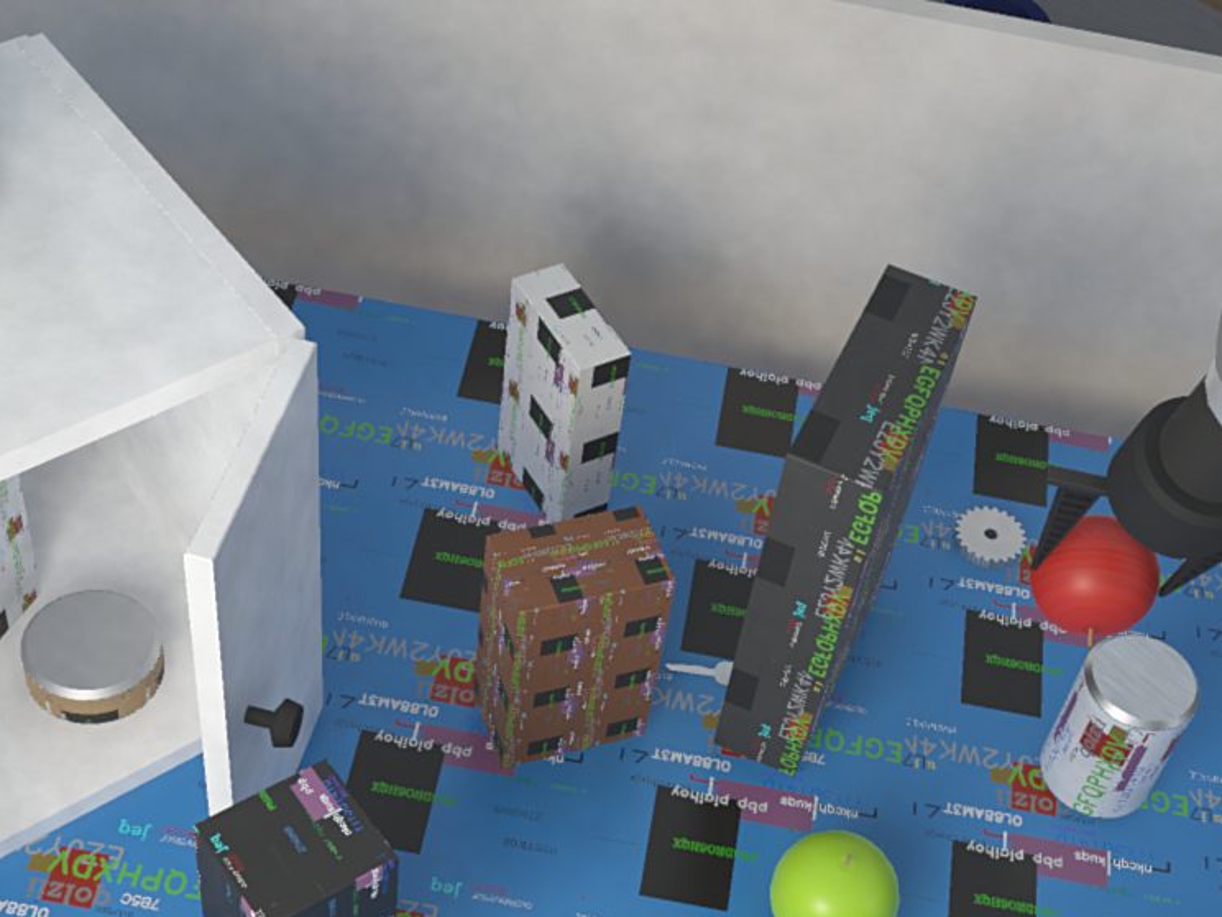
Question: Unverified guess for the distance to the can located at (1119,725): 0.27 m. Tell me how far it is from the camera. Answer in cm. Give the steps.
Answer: Physical size: about 7.0 cm
Opposite edges: (1067, 700), (1169, 752)
Apparent size = sqrt((1169 - 1067)^2 + (752 - 700)^2) = 114 px
Focal length: about 2020 px
Depth = focal length * physical size / apparent size = 2020 * 7.0 / 114 = 124.0 cm
